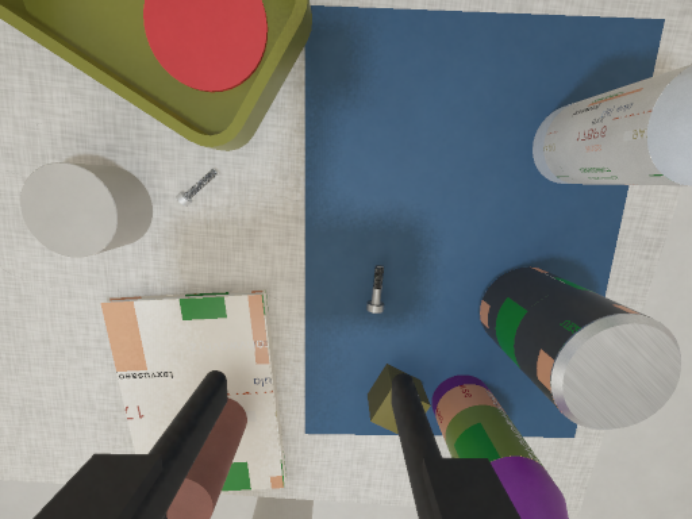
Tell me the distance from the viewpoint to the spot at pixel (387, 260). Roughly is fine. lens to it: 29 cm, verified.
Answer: Based on your figure, 29 cm.
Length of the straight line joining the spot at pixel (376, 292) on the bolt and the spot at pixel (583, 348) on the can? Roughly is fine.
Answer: It comes to 15 cm.
